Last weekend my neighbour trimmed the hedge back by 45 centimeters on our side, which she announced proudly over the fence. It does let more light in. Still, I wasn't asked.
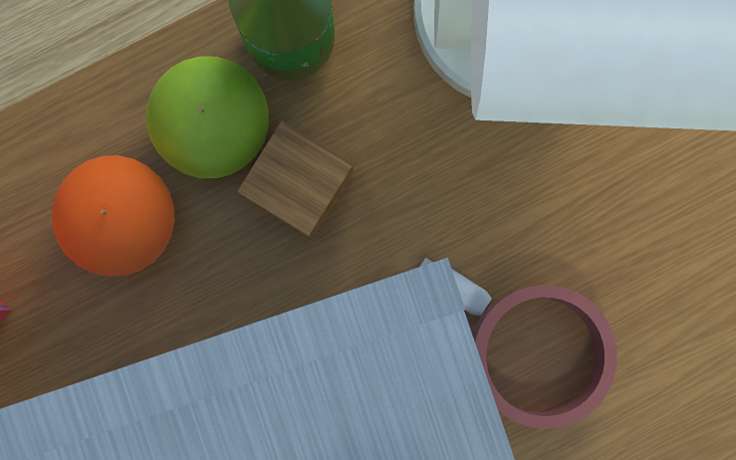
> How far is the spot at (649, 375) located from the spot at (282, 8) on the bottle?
about 36.6 centimeters
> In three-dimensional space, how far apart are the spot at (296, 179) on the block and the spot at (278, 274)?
about 8.1 centimeters
